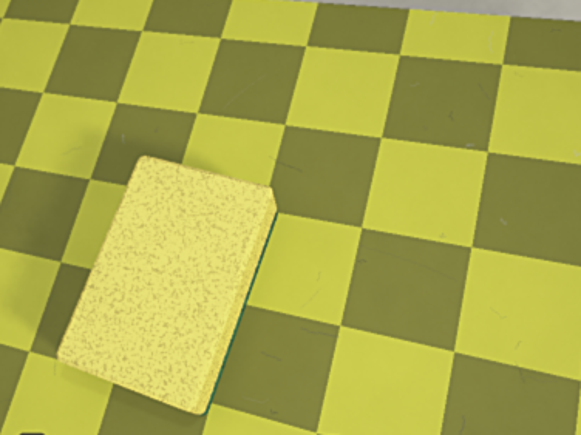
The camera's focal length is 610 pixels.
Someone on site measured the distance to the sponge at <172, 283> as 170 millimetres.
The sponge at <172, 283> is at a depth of 170 millimetres.
